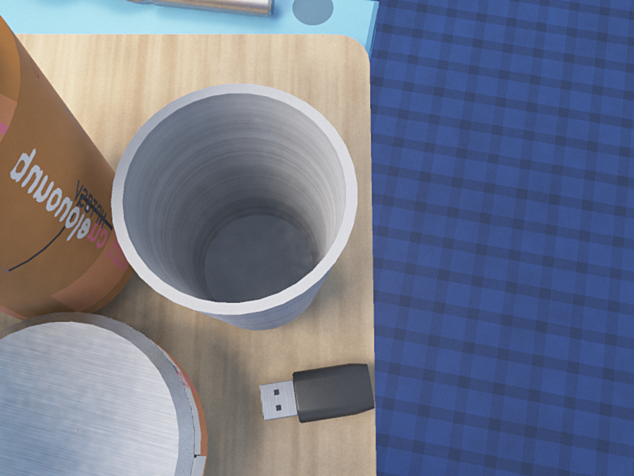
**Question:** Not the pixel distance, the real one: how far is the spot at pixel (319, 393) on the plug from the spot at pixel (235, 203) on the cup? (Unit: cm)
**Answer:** 7.4 cm

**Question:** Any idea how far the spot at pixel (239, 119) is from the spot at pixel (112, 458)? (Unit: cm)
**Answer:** 10.9 cm

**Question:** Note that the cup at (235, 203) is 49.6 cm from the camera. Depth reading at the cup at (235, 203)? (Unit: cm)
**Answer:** 49.6 cm

